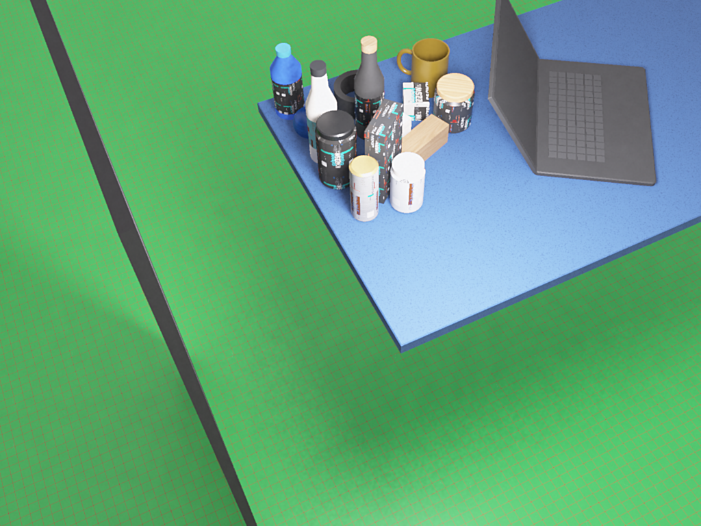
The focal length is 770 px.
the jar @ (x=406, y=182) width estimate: 0.06 m
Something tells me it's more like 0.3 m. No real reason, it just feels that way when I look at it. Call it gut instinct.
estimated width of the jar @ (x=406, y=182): 0.06 m
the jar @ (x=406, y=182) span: 0.12 m
